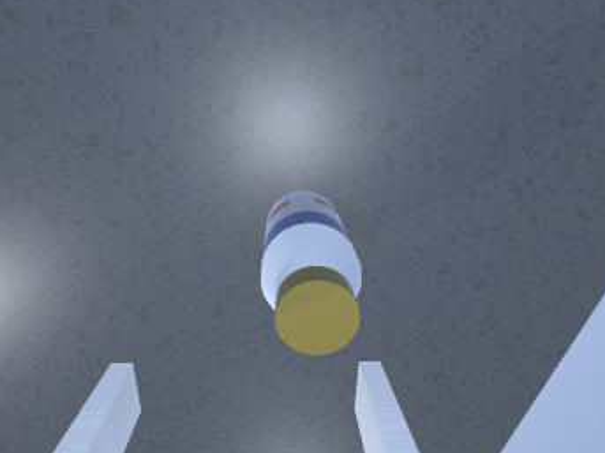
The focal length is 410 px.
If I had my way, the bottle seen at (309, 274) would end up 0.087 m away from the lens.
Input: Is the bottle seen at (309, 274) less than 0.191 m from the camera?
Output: yep
